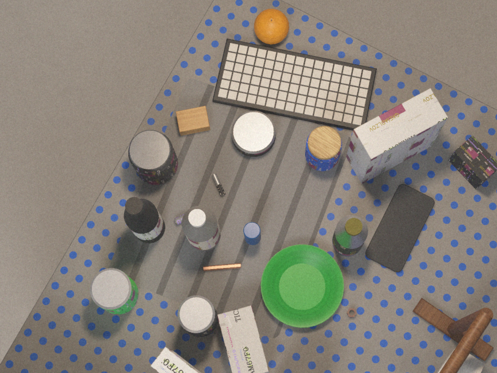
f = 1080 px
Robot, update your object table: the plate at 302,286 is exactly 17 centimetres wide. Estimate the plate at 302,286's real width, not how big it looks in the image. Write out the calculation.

Physical size = 17.0 cm (given)
Answer: 17.0 cm
